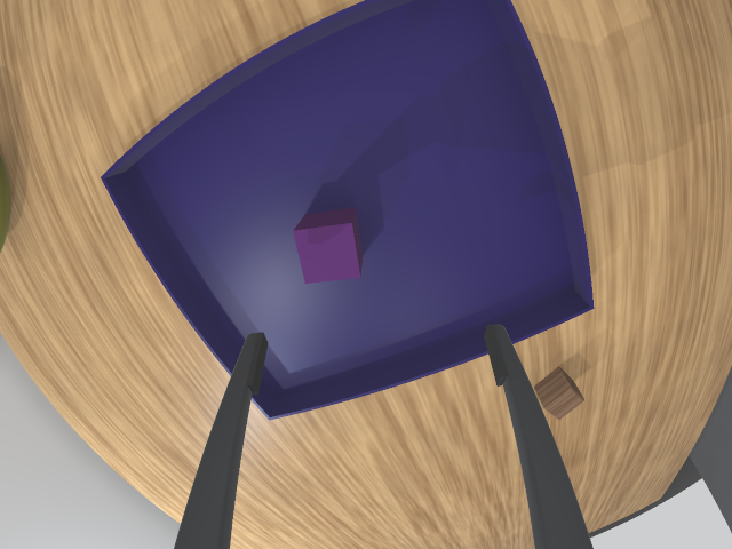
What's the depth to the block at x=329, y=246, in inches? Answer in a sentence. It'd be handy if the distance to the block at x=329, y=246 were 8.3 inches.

It's about 6.4 inches away.

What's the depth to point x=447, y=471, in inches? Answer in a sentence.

Point x=447, y=471 sits about 11.7 inches away.

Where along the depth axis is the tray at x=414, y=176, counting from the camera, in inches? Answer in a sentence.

It's 6.9 inches away.

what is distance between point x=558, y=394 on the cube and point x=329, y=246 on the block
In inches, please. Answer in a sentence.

The distance is about 7.8 inches.

